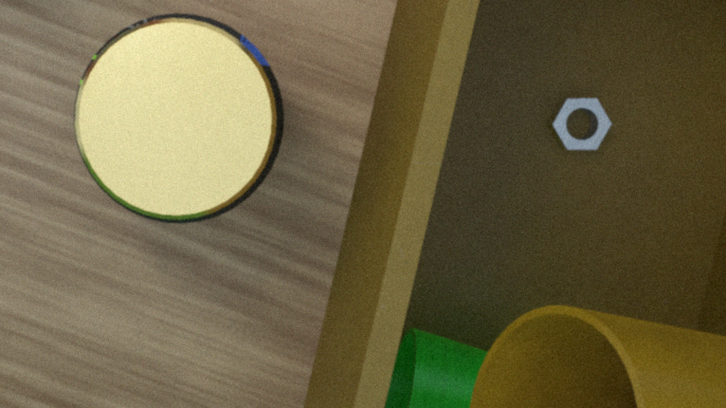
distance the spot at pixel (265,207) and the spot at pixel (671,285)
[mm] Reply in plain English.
About 214mm.
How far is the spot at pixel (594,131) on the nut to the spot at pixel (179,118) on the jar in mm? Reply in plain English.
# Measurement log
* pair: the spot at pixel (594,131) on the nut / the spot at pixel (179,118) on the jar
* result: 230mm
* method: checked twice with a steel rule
Using the given value, 230mm.
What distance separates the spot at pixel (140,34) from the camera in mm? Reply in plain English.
The depth is 418mm.
